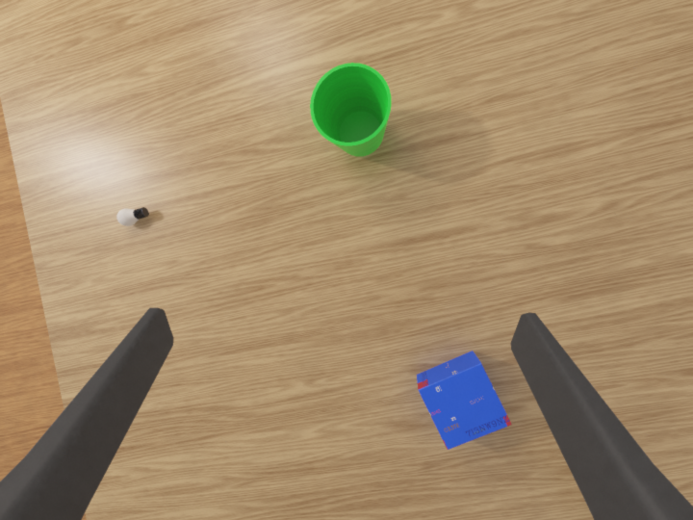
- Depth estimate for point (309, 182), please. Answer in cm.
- Roughly 41.1 cm.
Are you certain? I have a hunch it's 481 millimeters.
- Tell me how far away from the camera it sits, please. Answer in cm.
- Roughly 41.1 cm.
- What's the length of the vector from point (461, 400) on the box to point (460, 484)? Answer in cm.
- Roughly 11.9 cm.
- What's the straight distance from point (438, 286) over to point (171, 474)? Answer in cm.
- Roughly 39.2 cm.
